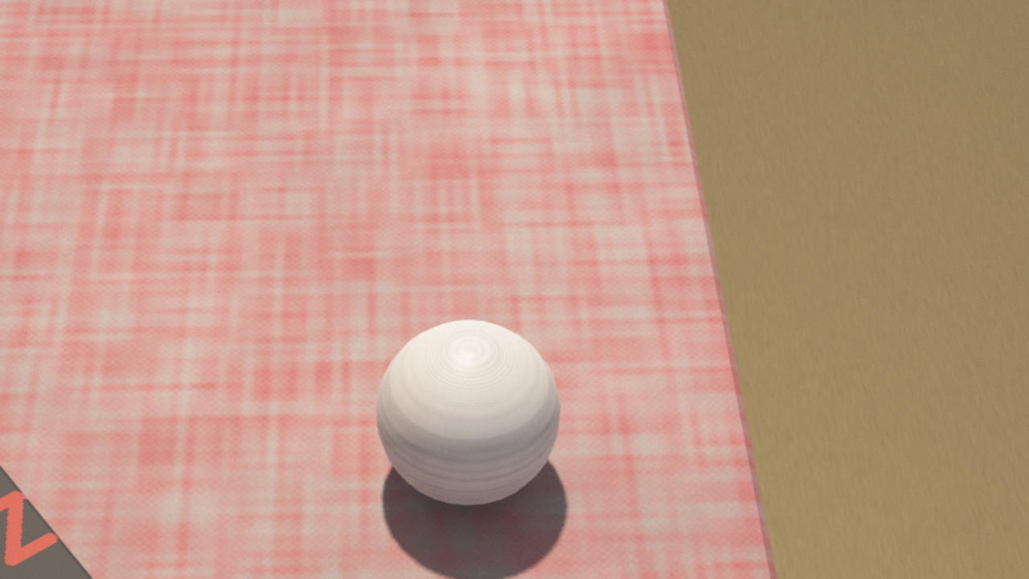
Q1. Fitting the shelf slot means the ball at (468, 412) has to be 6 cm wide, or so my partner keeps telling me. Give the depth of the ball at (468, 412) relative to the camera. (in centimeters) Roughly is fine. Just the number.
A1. 43

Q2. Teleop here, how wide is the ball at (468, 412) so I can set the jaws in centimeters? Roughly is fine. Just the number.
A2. 4

